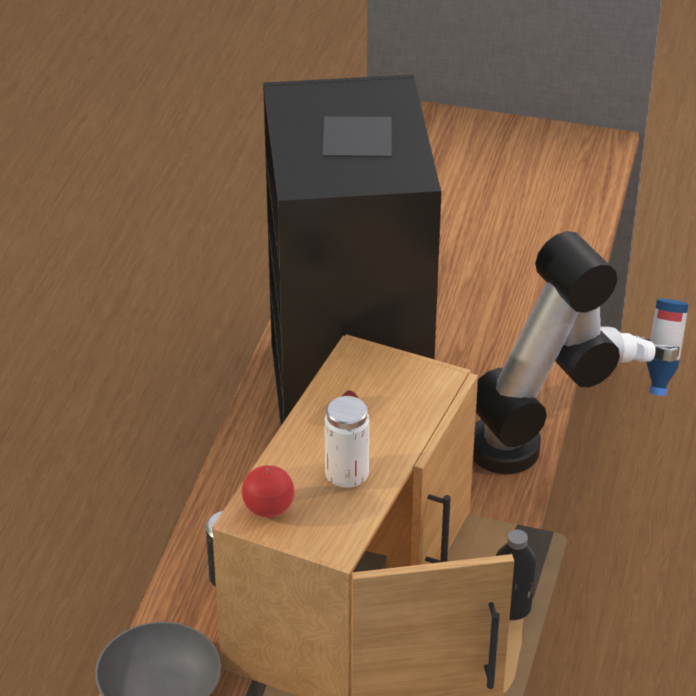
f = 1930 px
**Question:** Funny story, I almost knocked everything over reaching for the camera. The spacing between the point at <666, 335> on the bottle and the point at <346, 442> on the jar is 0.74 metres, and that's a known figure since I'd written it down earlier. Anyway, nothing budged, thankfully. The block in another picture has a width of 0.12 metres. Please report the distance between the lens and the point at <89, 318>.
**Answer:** 4.12 metres.

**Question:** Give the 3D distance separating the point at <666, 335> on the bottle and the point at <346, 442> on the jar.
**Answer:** 0.74 metres

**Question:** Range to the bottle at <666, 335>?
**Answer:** 3.01 metres.

